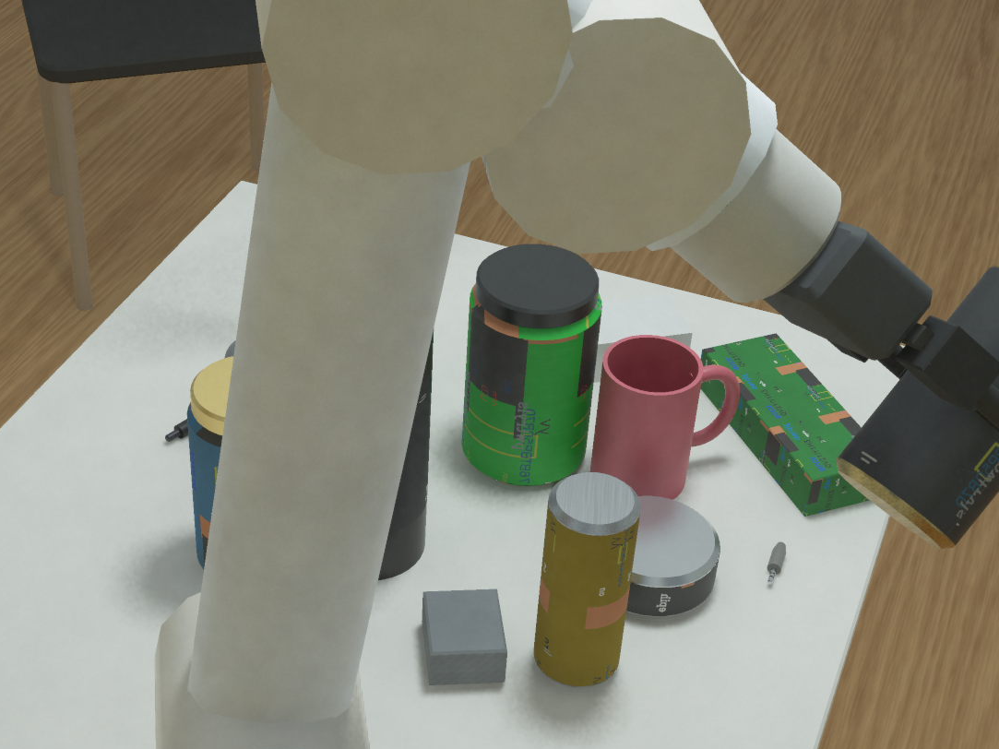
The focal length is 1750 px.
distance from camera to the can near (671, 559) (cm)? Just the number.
110.8
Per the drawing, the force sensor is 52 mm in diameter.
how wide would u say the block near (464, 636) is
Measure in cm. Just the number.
4.9
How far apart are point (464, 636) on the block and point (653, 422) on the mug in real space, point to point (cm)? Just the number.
20.4
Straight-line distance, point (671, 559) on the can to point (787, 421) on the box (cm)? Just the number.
17.3
